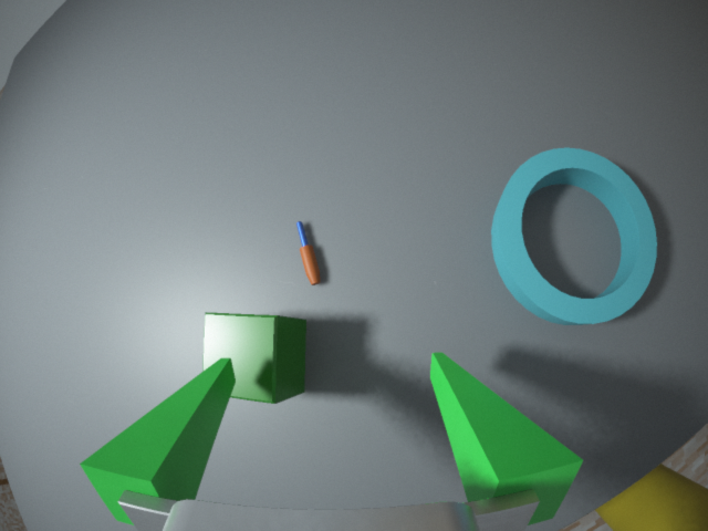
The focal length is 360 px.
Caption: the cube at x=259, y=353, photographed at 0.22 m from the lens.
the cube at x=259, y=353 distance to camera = 0.22 m.
